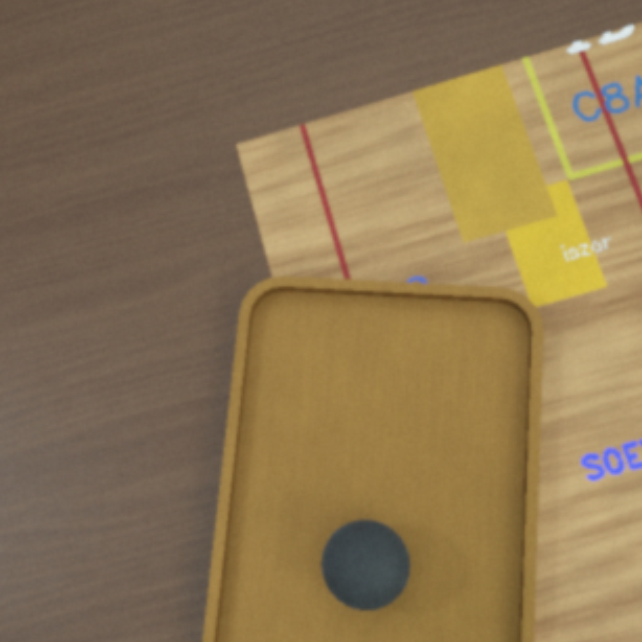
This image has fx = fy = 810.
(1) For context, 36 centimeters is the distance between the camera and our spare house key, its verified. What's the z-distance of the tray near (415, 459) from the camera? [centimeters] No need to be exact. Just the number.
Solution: 39
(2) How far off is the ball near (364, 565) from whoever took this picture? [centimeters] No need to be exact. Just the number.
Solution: 34
